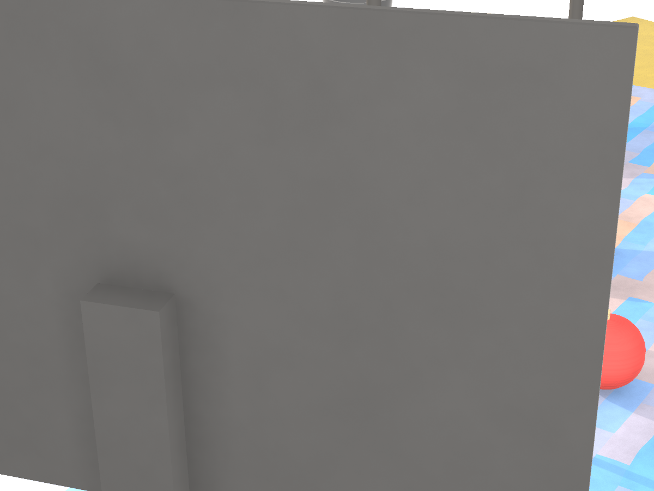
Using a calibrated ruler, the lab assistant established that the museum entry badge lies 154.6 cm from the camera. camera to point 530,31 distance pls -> around 62.8 cm
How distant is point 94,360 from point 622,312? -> around 72 cm
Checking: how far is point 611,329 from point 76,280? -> around 56.7 cm
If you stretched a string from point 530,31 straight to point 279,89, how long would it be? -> around 14.8 cm
